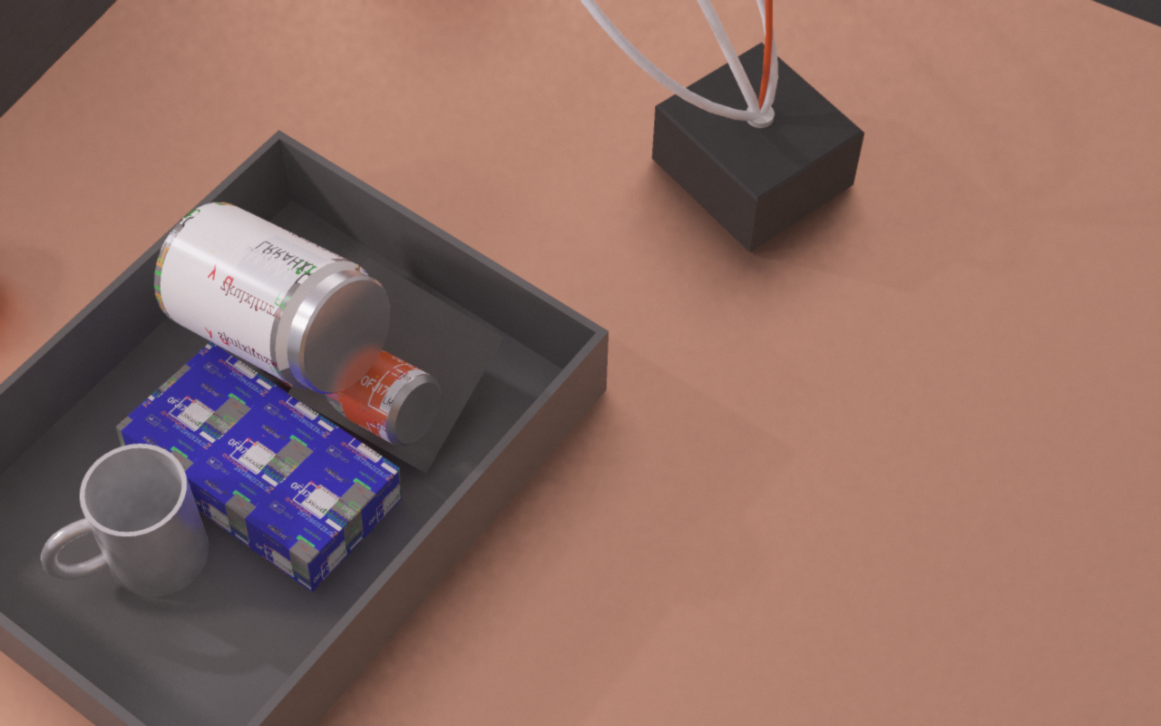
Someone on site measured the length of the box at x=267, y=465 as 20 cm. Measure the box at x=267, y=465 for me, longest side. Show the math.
Actual span = 20.0 cm (as stated)
Answer: 20.0 cm
